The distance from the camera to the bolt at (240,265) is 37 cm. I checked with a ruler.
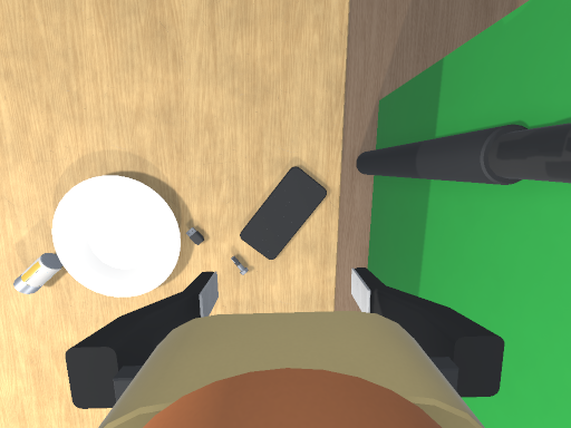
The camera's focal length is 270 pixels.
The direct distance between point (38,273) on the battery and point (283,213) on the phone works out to 32.5 cm.
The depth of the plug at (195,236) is 36.1 cm.
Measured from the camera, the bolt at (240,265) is 37 cm away.
